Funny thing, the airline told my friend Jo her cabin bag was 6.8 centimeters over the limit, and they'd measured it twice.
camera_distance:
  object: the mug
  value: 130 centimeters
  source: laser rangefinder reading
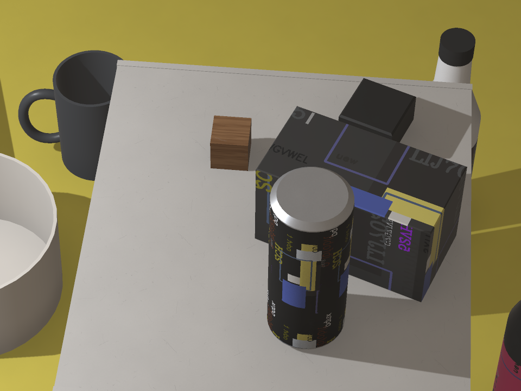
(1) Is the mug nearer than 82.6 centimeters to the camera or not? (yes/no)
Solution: No
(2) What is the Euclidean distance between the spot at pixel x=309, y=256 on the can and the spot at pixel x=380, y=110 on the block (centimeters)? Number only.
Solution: 18.5
